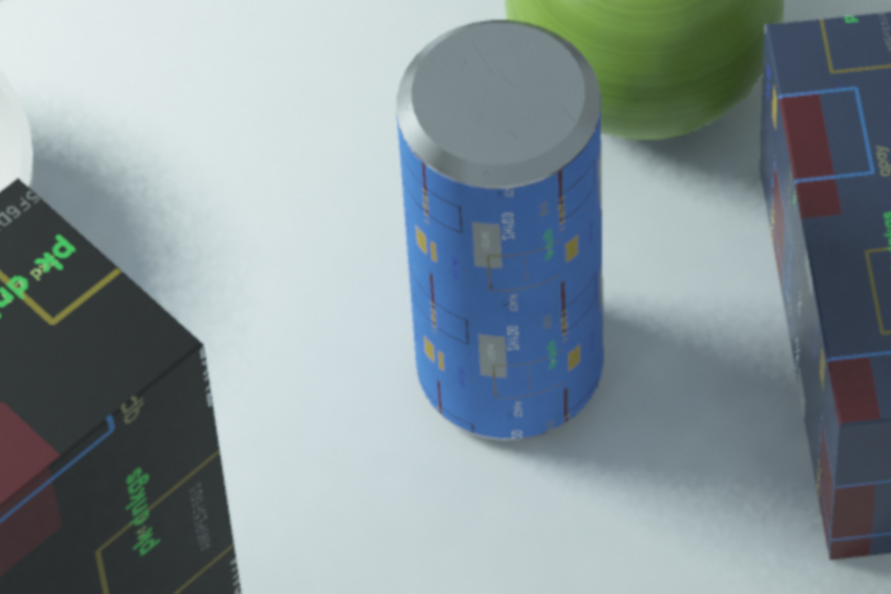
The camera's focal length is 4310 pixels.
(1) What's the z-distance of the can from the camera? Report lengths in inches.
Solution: Around 43.9 in.
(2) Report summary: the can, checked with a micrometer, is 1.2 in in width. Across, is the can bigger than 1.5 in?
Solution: No.
